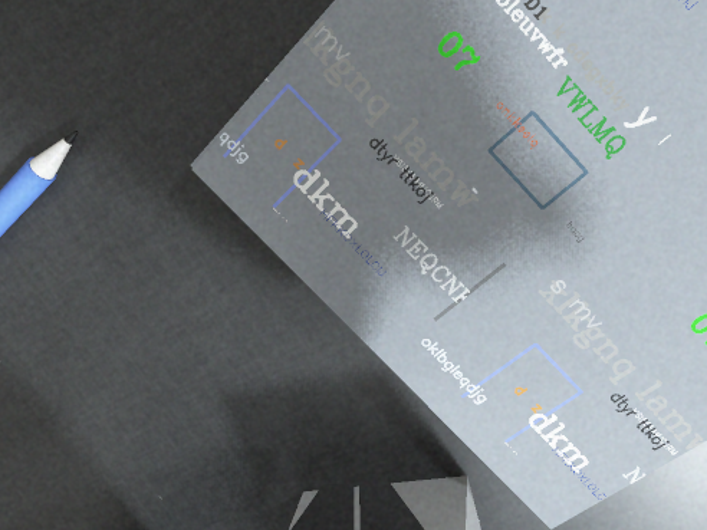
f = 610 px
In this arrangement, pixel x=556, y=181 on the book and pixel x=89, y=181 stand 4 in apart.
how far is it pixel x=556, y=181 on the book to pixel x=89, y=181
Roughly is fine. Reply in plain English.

Straight line: 4 in.

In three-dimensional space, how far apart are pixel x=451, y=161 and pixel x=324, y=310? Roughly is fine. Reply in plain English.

2 in

